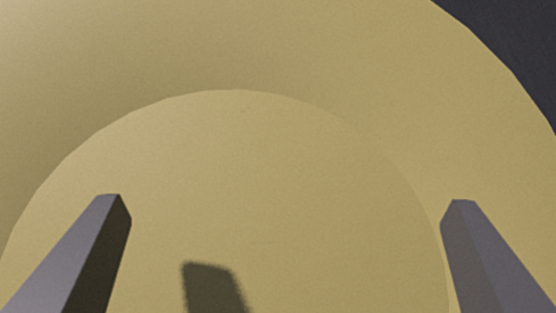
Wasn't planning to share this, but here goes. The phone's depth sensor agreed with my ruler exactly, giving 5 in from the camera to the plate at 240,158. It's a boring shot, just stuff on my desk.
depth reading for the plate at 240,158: 5 in
